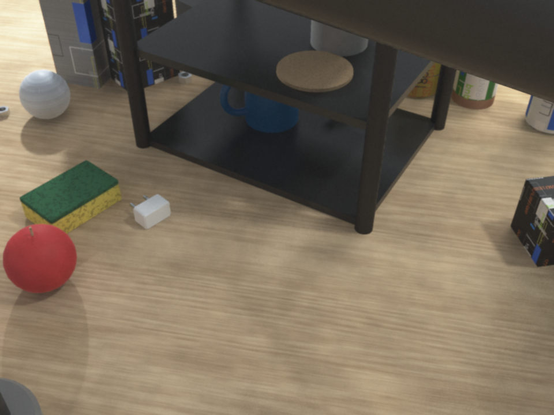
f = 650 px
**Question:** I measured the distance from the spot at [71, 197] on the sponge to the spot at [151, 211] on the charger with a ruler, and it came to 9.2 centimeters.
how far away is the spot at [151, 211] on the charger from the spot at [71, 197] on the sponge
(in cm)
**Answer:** 9.2 centimeters

